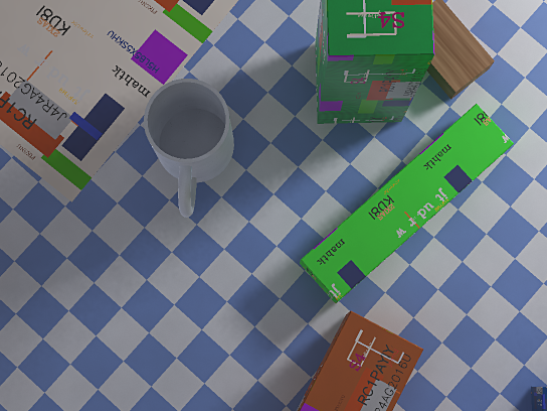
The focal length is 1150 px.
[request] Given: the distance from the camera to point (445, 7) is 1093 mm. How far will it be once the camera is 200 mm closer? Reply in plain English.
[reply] Going by the figure you gave, it's 893 mm.
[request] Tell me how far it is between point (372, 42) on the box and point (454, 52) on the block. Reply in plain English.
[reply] Going straight from point (372, 42) on the box to point (454, 52) on the block covers 235 mm.
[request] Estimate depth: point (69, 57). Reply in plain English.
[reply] The z-distance from the camera to point (69, 57) is 1117 mm.
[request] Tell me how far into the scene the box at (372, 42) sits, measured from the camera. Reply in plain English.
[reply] The range from the camera to the box at (372, 42) is 873 mm.
